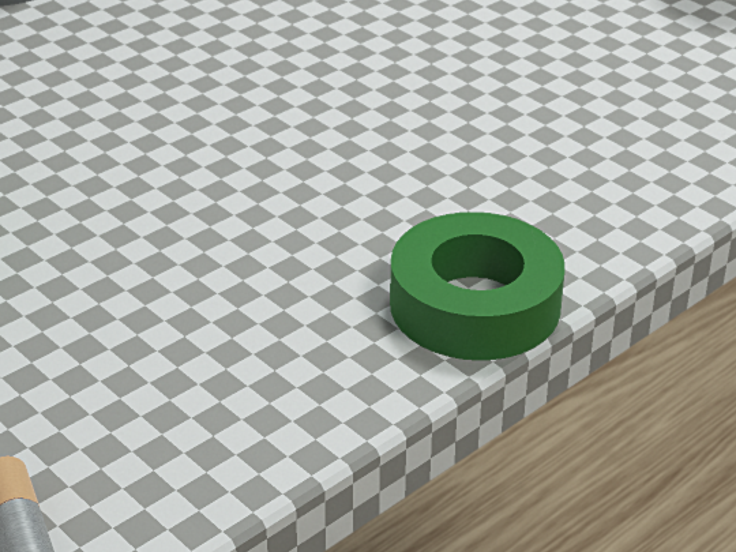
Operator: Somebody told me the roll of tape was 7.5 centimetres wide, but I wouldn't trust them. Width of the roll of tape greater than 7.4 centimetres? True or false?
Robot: False.
